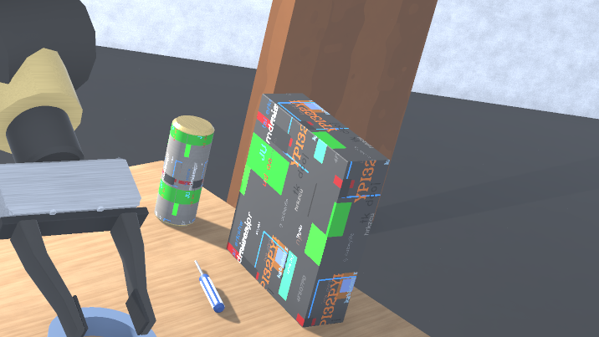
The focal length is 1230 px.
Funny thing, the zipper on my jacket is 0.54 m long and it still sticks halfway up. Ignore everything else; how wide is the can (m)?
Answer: 0.05 m.
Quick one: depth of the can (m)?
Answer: 1.51 m.
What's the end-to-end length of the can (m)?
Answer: 0.14 m.
